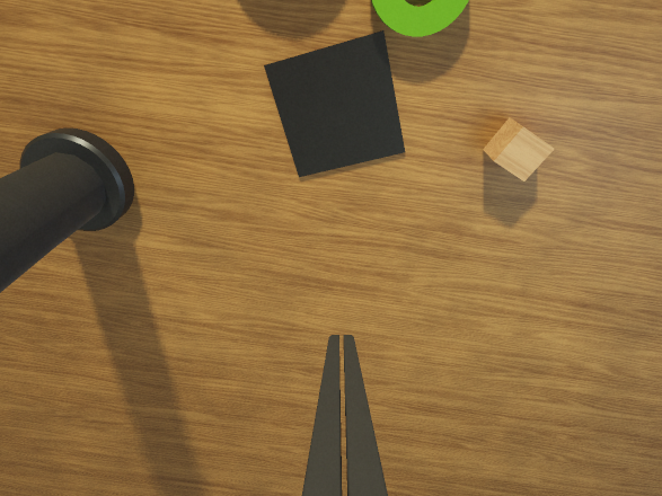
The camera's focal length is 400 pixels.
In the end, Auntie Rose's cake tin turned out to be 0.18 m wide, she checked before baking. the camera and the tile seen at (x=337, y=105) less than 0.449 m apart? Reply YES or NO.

YES

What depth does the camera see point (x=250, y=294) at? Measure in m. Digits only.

0.416

